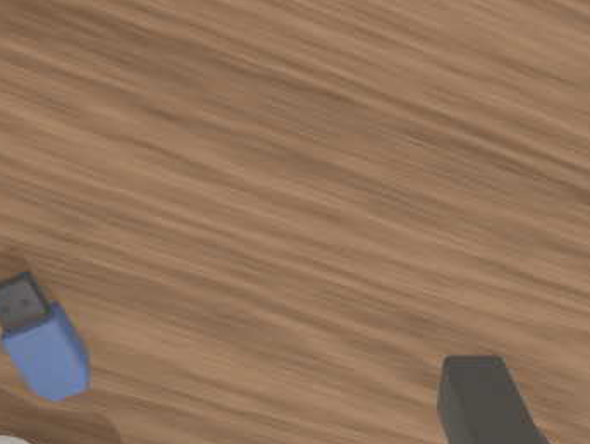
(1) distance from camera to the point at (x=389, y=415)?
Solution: 0.232 m
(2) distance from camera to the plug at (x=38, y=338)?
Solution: 0.193 m
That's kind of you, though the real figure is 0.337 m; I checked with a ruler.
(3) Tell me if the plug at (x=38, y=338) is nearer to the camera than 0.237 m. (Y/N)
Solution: N
